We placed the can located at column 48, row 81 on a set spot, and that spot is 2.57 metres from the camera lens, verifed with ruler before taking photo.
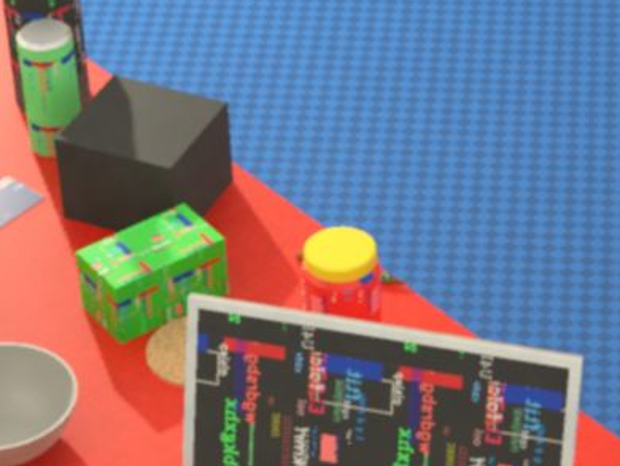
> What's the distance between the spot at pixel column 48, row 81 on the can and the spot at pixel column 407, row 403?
Approximately 0.63 metres
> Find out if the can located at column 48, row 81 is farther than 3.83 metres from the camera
No
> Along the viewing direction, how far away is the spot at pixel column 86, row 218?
Approximately 2.54 metres
